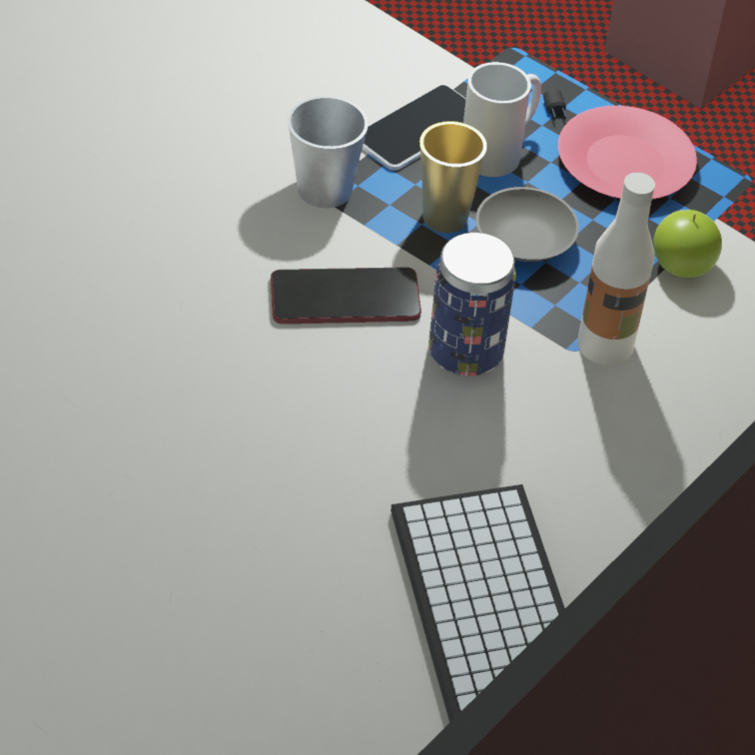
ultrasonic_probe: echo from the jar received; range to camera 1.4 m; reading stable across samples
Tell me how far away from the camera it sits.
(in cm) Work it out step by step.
Distance = 140.0 cm (your figure)
Answer: 140.0 cm
